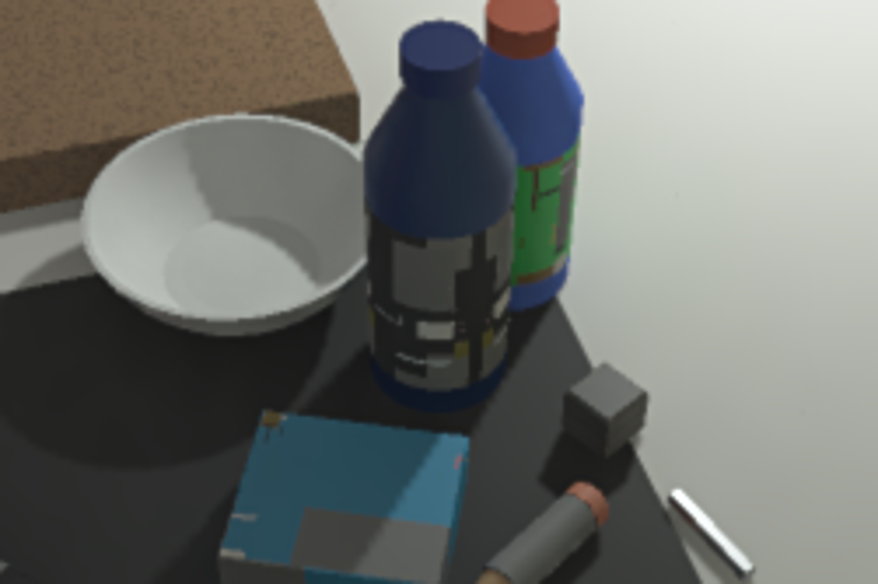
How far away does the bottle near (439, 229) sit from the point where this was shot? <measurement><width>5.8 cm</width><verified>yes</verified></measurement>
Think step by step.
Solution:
Physical size = 5.8 cm, as given
Opposite edges: (365, 216), (512, 216)
Size in the image = 512 - 365 = 147 px
Focal length ≈ 1640 px
Distance from the camera = focal length × physical size / size in the image = 1640 × 5.8 / 147 = 64.7 cm
